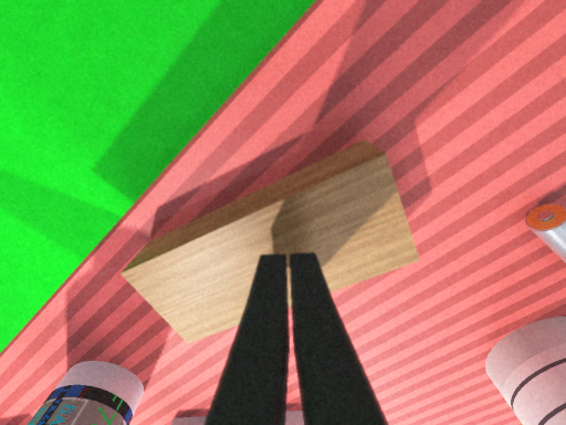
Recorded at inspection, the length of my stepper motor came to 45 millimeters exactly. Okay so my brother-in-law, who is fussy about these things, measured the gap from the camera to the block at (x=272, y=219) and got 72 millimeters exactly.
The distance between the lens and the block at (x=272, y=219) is 72 millimeters.
